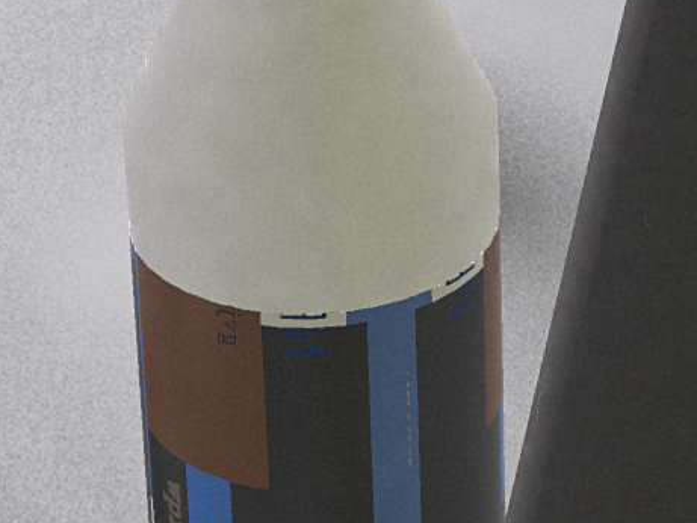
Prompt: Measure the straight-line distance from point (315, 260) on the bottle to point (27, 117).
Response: 12 in

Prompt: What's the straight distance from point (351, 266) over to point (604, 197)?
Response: 14 in

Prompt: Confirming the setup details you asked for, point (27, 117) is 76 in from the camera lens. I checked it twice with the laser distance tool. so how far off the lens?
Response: 76 in

